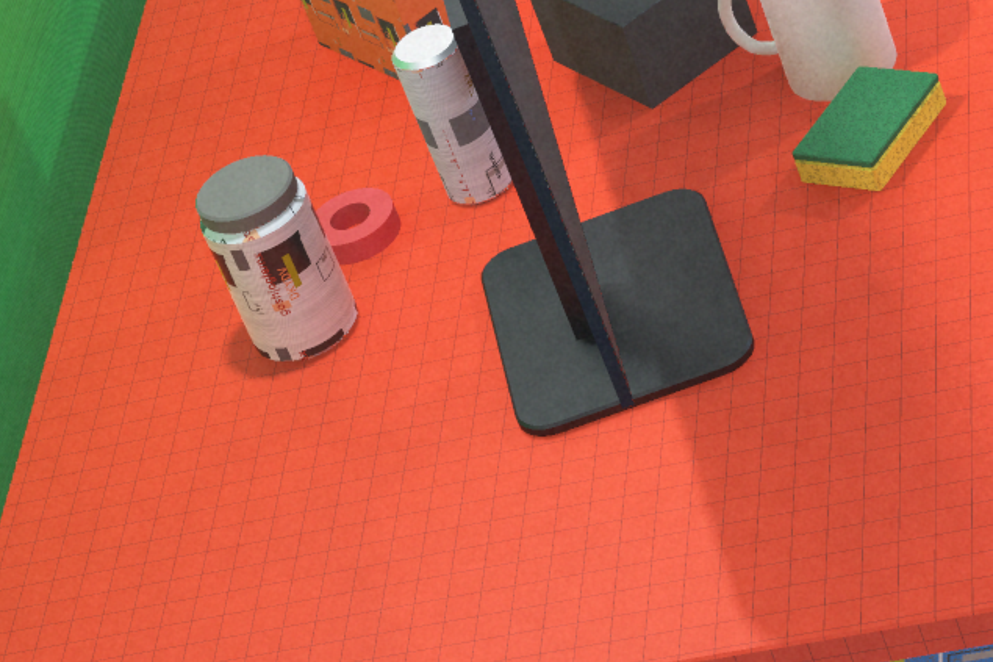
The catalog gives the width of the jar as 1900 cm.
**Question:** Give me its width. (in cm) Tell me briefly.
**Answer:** 1900 cm can't be right. It looks like about 8 cm.

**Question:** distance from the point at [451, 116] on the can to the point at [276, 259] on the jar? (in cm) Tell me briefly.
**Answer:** Approximately 18 cm.

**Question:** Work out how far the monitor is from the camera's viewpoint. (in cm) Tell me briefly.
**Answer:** About 277 cm from the camera.

